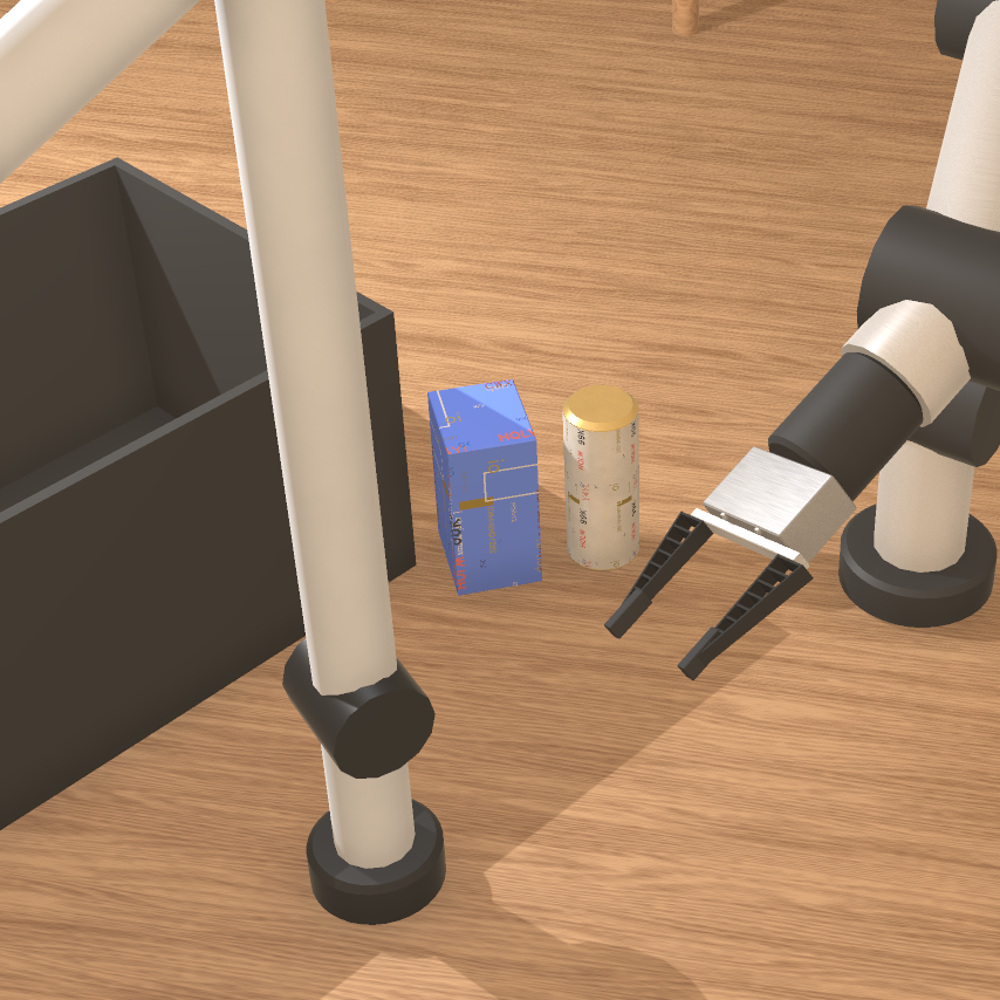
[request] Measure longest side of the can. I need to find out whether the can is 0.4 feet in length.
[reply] Roughly 0.5 feet.
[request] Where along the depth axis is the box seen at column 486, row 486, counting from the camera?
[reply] Roughly 4.8 feet.
